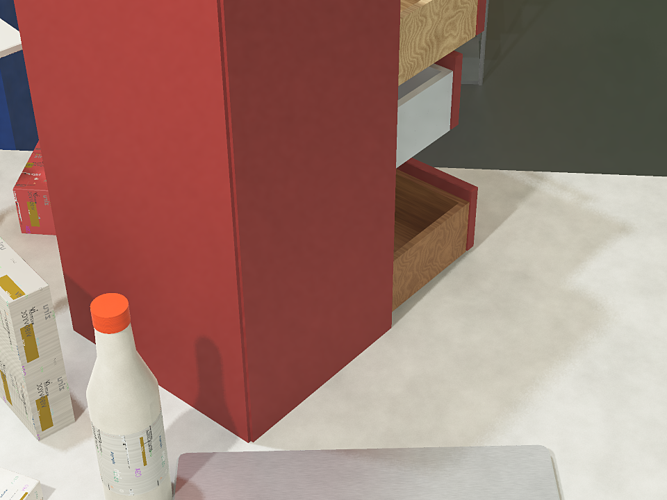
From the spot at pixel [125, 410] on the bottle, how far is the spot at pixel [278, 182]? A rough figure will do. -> 0.23 m.
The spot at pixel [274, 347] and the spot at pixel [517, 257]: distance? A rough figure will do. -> 0.37 m.
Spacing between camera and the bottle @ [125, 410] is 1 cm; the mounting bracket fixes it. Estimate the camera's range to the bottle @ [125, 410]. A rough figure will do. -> Roughly 1.03 m. The 1 cm figure must have the wrong number or unit.
